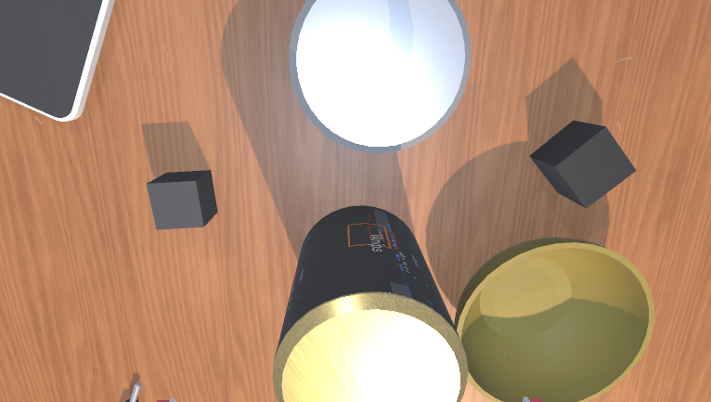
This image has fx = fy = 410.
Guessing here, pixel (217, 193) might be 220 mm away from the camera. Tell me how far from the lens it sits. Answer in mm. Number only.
239
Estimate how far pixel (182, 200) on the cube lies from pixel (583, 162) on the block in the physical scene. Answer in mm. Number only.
208
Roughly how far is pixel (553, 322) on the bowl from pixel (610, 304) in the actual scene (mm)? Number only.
36
